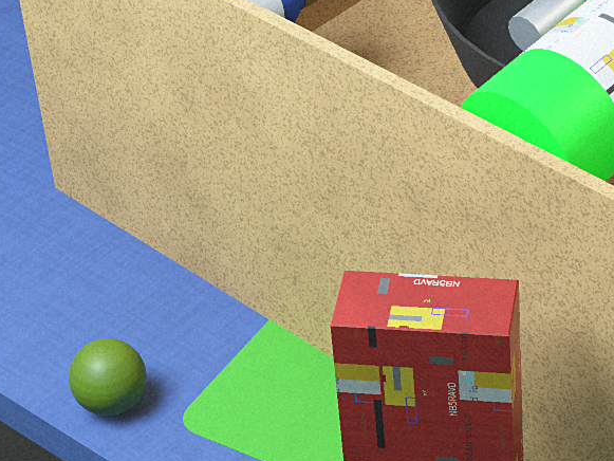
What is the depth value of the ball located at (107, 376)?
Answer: 1249mm
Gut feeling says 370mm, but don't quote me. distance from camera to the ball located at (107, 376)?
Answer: 1249mm
